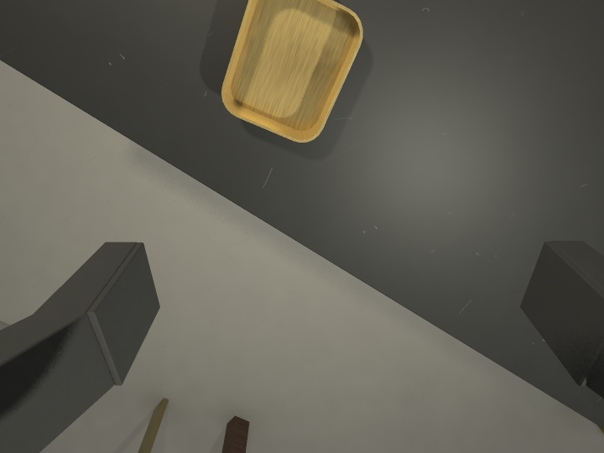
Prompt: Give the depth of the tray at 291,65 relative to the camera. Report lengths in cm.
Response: 37 cm

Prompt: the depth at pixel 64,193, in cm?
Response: 144 cm

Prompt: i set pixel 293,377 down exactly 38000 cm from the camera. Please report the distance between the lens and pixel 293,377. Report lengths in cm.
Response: That 38000 cm doesn't fit this picture. I'd estimate 195 cm.

